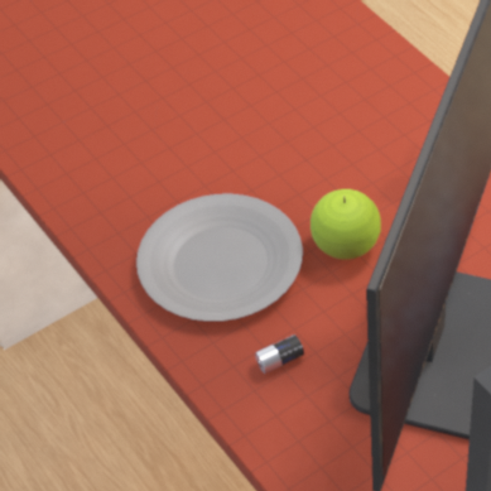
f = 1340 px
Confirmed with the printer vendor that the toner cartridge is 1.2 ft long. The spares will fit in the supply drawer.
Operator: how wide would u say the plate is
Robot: 0.6 ft.
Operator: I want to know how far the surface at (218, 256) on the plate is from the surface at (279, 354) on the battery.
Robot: 0.6 ft.
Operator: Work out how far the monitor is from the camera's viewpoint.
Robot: 4.2 ft.
